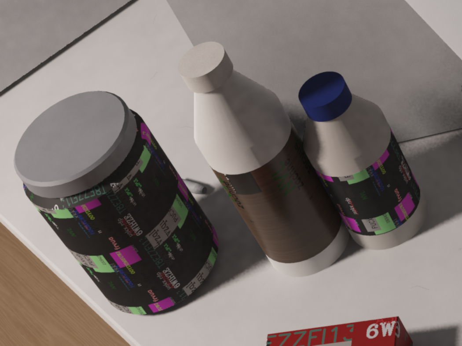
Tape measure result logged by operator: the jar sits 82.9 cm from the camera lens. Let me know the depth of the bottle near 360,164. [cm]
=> The depth at the bottle near 360,164 is 81.2 cm.
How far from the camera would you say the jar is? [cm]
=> The jar is at a depth of 82.9 cm.
